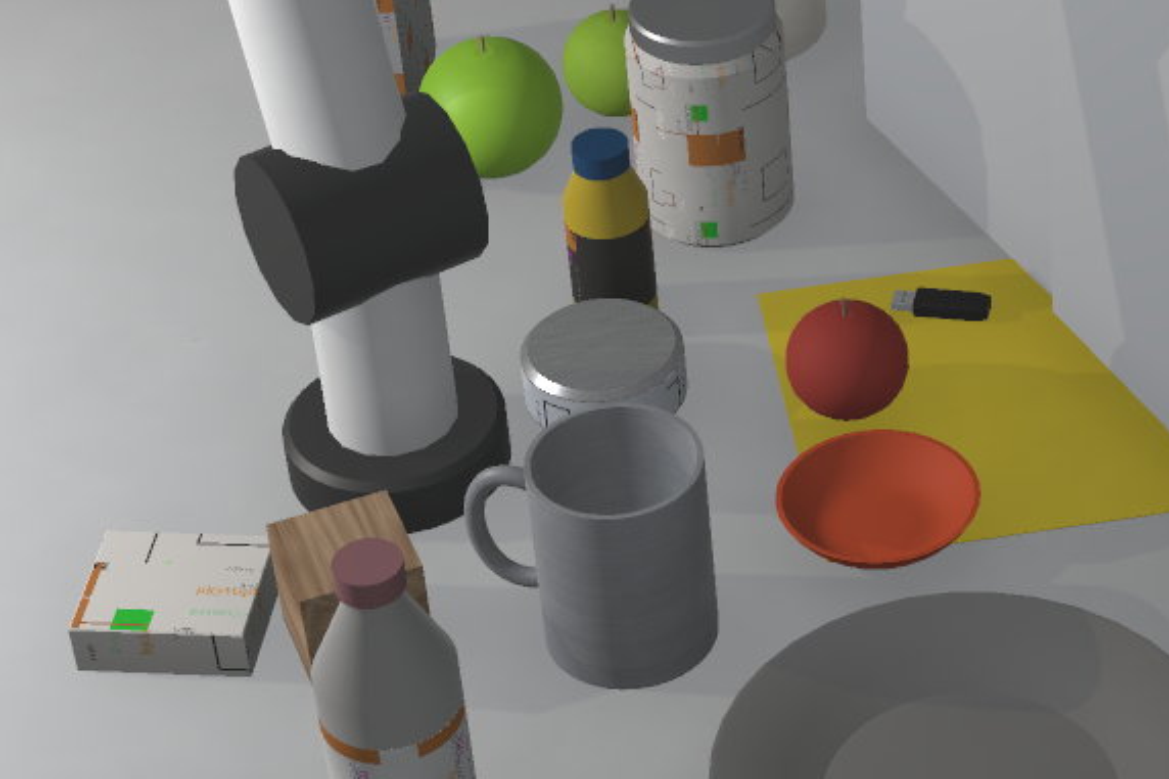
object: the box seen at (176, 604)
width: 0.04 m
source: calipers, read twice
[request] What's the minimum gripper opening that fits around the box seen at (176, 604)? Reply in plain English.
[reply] The true width of the box seen at (176, 604) is 0.04 m.
